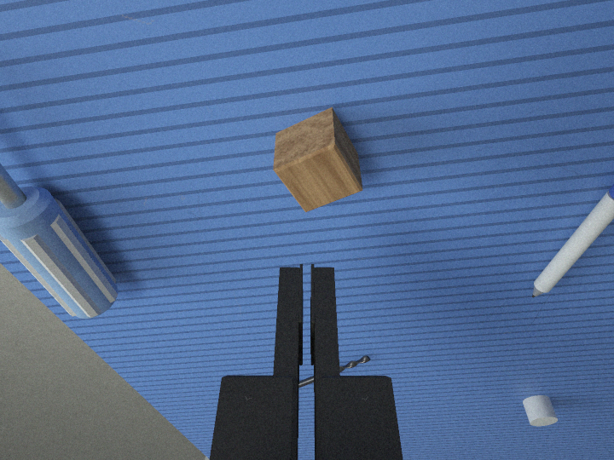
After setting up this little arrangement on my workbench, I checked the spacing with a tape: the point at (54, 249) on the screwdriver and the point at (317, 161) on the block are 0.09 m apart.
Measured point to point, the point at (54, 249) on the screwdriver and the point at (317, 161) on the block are 0.09 m apart.
